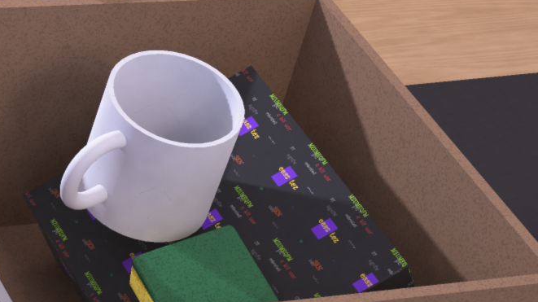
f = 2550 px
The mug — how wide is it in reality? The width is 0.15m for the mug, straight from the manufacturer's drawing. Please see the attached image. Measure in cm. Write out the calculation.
True size = 15.0 cm (as stated)
So the width is 15.0 cm.
